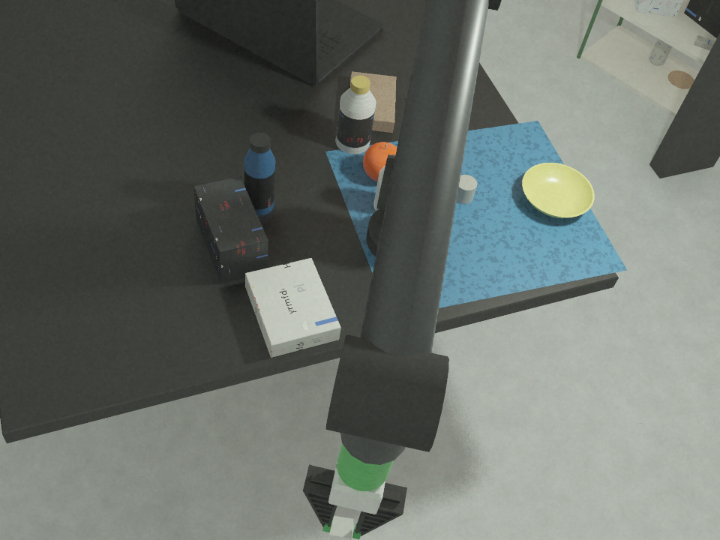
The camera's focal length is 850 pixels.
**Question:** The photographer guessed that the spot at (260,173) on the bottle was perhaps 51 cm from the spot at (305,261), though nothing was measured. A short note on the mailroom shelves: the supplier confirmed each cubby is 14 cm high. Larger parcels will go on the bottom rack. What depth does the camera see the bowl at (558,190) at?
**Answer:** roughly 143.2 cm

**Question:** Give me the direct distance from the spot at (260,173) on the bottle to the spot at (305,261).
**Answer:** roughly 14.6 cm

